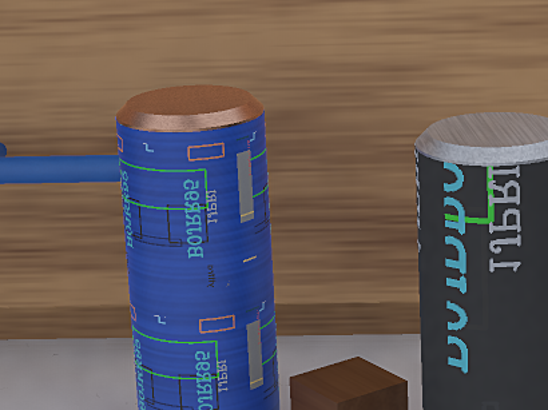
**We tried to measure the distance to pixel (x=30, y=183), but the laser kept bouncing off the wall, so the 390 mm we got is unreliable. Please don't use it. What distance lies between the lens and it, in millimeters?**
771 mm

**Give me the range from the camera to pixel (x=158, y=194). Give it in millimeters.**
638 mm

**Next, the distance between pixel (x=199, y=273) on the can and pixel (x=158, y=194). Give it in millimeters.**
32 mm

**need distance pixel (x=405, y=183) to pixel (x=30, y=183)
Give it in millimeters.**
159 mm

